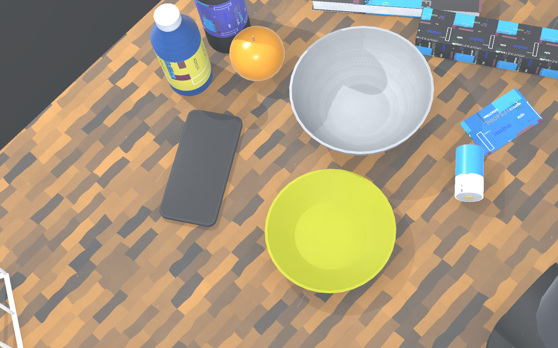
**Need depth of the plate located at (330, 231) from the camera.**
Around 1.077 m.

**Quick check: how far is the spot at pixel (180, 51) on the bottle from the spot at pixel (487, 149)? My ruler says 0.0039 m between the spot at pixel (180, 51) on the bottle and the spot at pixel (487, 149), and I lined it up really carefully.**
I think there's been a mix-up: it looks like 0.386 m, not 0.0039 m.

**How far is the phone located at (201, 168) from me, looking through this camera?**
Around 1.12 m.

